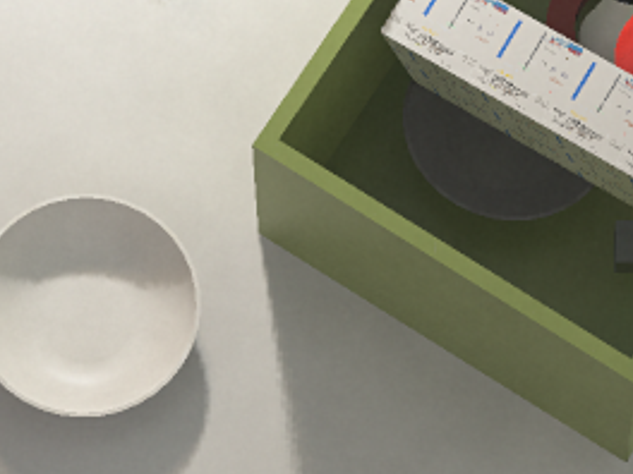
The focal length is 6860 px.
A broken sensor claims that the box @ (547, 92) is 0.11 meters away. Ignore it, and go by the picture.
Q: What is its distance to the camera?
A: Maybe 4.53 meters.
